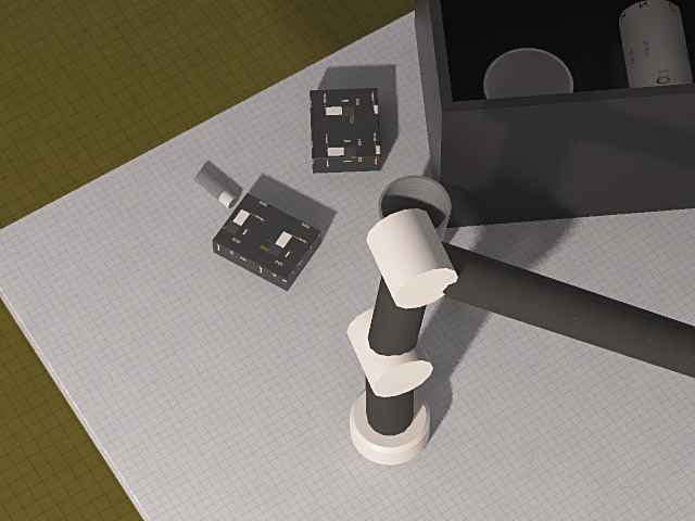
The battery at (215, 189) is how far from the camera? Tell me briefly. Around 2.62 m.
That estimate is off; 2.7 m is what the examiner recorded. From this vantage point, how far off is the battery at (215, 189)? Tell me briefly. The depth is 2.7 m.
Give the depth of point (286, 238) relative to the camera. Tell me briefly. The depth is 2.65 m.
